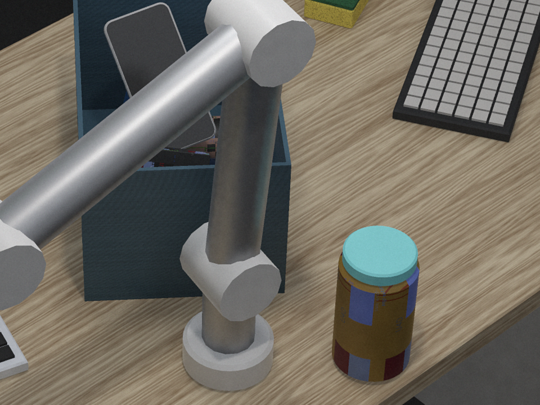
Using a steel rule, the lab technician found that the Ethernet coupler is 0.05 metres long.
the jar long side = 0.15 metres
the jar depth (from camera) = 1.92 metres
